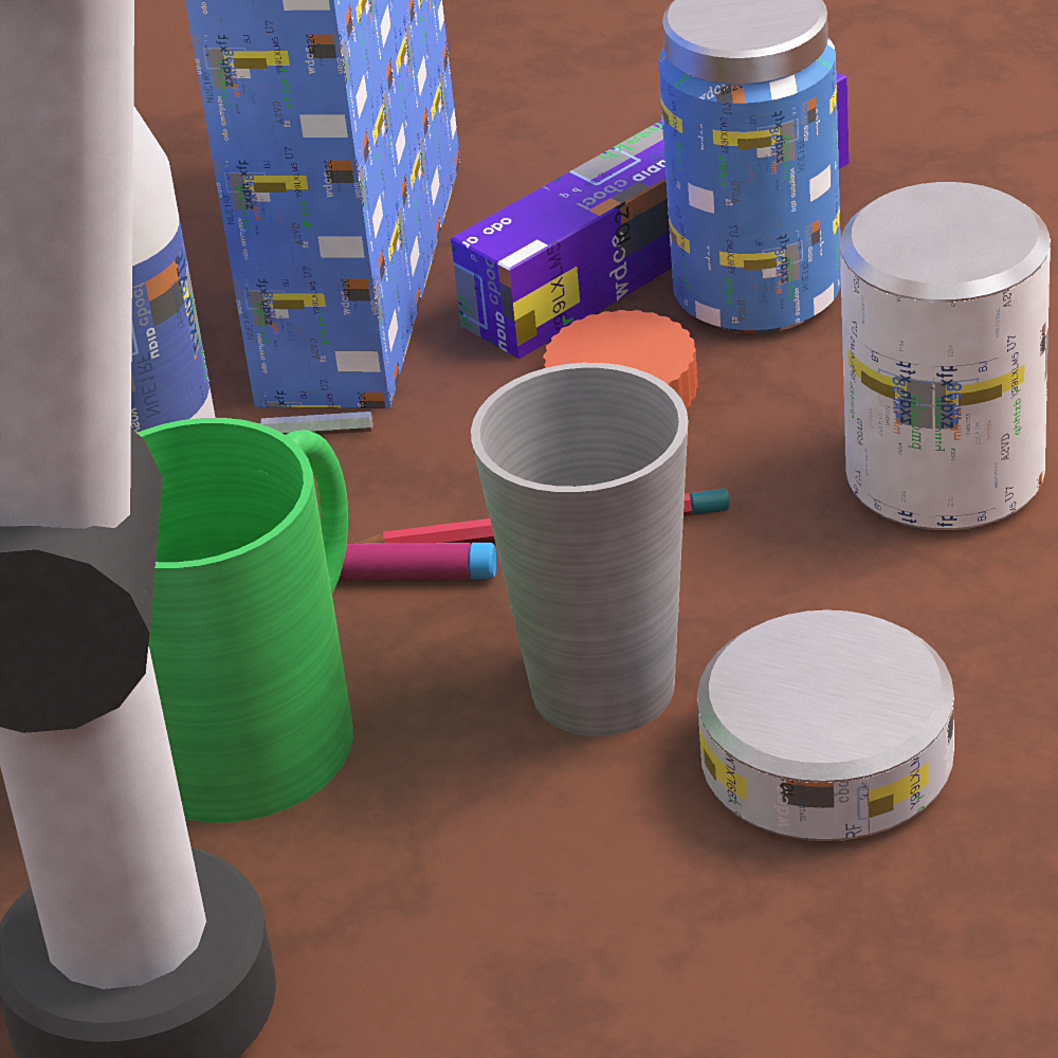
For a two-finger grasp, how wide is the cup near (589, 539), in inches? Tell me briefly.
roughly 2.4 in
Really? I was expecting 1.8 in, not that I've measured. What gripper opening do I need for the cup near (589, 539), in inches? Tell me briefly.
Maybe 2.4 in.
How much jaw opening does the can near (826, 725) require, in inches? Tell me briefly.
I'd say 3.3 in.
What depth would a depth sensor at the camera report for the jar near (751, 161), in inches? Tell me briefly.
I'd say 47.3 in.
